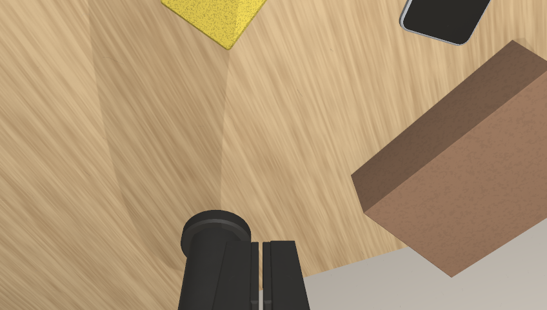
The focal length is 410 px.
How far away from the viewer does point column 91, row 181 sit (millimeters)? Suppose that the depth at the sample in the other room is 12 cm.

487

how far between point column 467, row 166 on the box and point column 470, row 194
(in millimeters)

38

